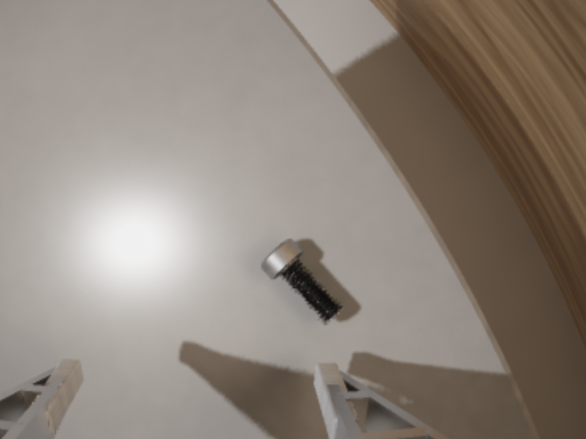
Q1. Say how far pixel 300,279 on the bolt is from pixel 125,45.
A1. 10.5 cm

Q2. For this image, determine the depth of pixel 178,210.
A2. 14.2 cm

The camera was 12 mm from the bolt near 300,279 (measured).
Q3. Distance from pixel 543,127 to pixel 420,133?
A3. 27.7 cm

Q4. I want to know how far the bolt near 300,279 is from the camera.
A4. That 12 mm doesn't fit this picture. I'd estimate 12.4 cm.

